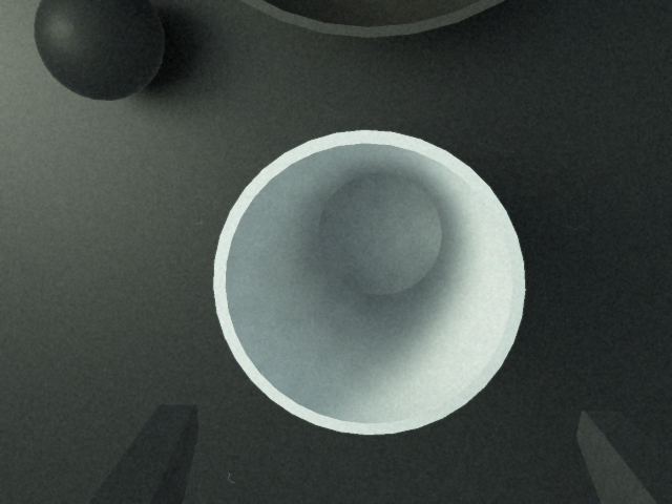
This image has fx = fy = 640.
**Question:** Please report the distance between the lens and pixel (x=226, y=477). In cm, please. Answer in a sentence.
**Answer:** Its depth is about 27.3 cm.

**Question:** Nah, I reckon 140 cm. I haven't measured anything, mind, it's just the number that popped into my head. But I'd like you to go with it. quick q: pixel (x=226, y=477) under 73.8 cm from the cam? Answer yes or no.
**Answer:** yes

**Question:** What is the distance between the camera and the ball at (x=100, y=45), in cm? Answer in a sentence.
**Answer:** The depth is 20.6 cm.

